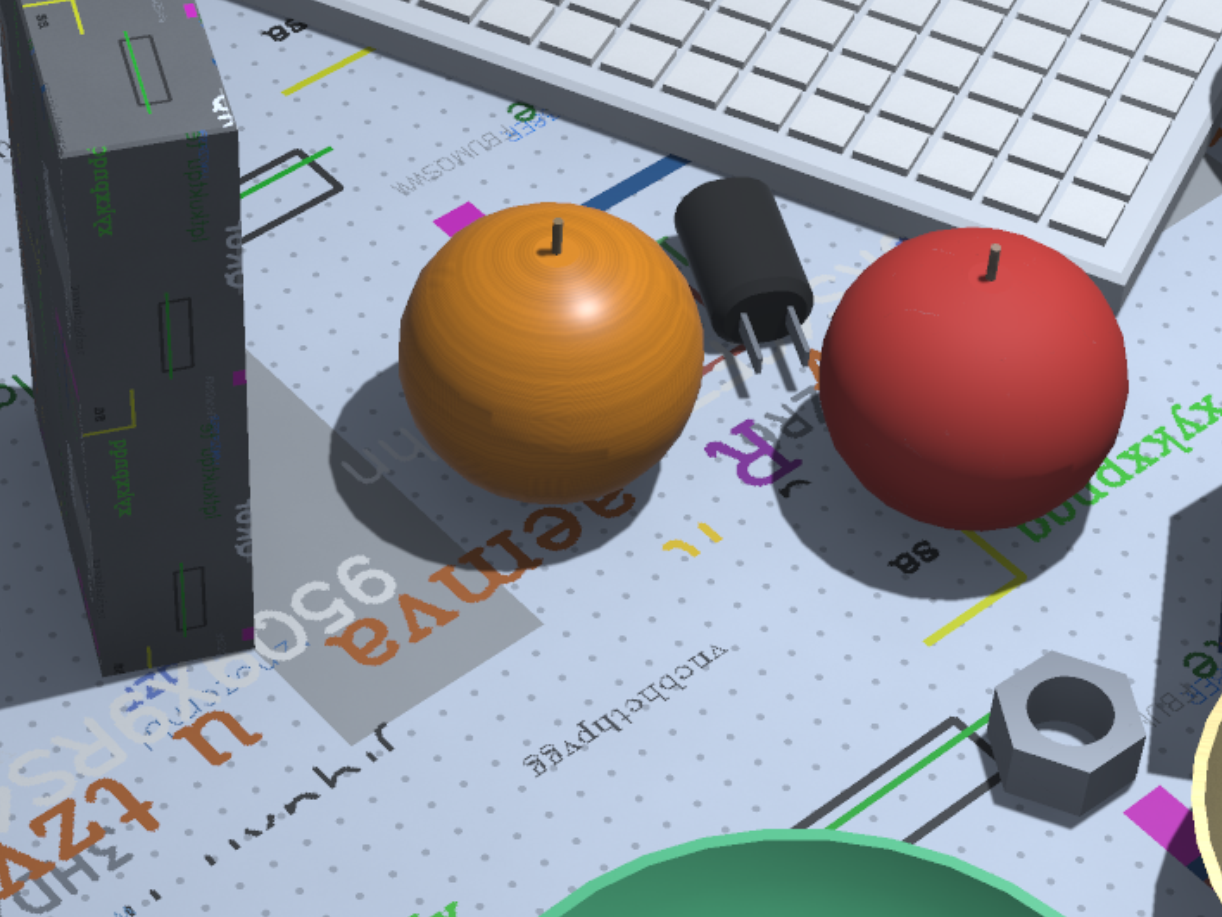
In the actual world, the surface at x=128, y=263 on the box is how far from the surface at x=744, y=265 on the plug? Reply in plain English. The straight-line distance between the surface at x=128, y=263 on the box and the surface at x=744, y=265 on the plug is 0.22 m.
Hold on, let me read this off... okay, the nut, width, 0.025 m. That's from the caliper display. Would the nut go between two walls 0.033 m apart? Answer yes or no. Yes.
